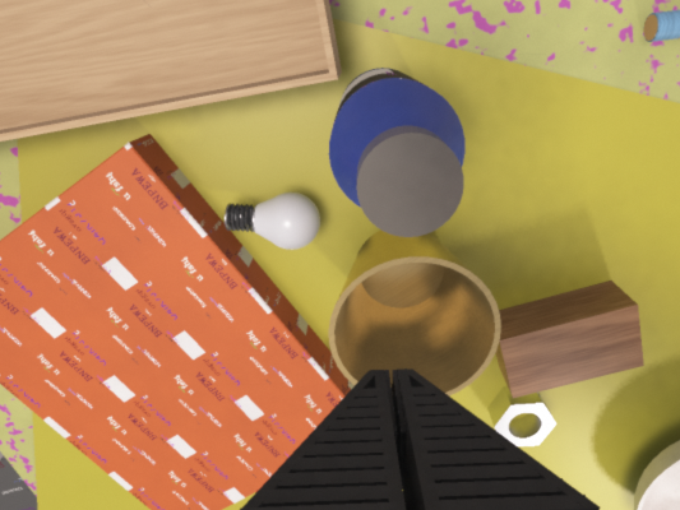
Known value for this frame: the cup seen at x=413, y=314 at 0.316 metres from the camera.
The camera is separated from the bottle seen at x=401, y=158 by 0.13 metres.
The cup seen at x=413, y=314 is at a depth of 0.316 metres.
